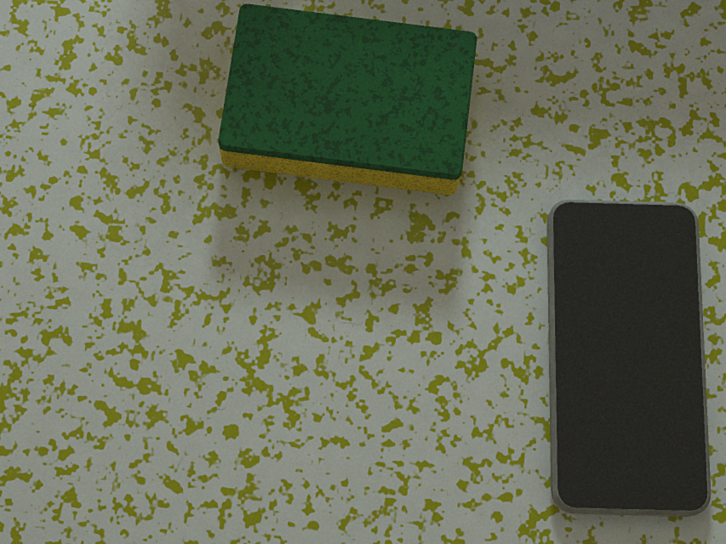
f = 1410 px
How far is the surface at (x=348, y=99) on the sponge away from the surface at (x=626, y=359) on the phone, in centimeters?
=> 17.6cm
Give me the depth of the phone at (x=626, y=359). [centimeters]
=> 64.7cm
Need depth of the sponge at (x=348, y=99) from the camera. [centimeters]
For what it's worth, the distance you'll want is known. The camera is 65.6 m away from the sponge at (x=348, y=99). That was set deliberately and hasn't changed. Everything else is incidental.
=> It looks closer to 65.6cm, so I'd double-check that 65.6 m.
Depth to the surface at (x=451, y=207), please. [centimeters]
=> 67.3cm
